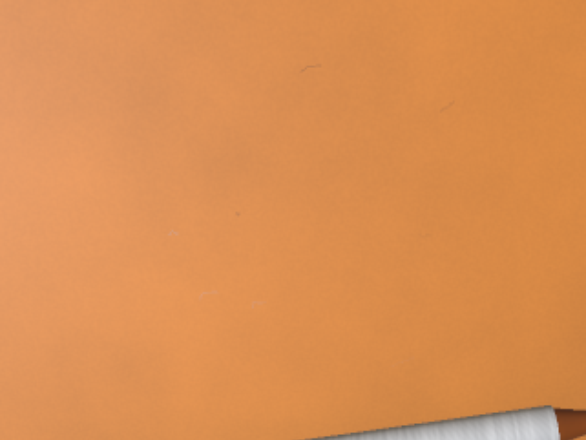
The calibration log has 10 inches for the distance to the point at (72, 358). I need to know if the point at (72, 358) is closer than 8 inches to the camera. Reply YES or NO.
NO

